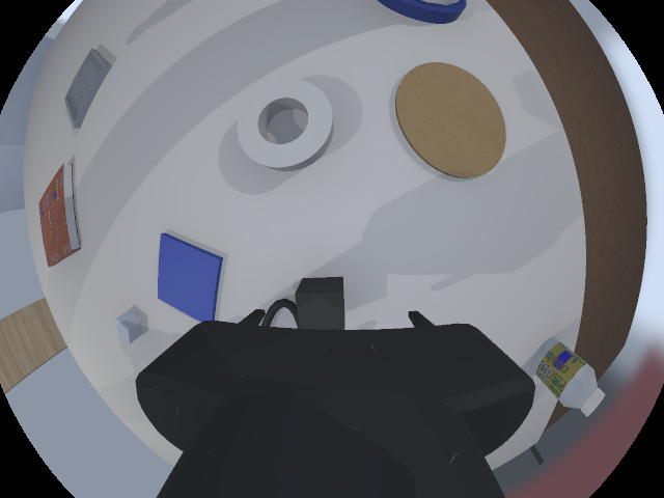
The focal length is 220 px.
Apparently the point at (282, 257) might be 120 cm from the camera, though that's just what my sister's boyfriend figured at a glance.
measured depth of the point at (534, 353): 17 cm
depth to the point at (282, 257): 15 cm
